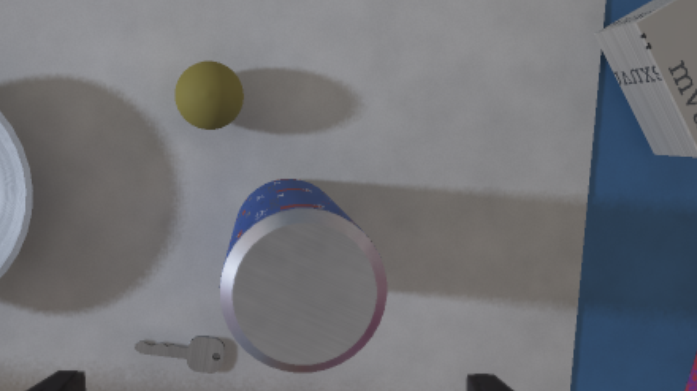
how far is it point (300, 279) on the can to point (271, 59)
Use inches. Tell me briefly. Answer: Close to 6.2 in.
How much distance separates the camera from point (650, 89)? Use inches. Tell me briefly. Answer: I'd estimate 13.1 in.
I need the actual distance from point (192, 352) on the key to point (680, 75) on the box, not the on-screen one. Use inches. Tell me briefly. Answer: I'd say 10.5 in.
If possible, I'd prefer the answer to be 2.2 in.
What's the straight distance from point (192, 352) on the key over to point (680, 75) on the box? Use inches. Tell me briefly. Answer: About 10.5 in apart.
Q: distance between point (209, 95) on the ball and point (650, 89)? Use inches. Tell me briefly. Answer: About 8.2 in, straight-line.
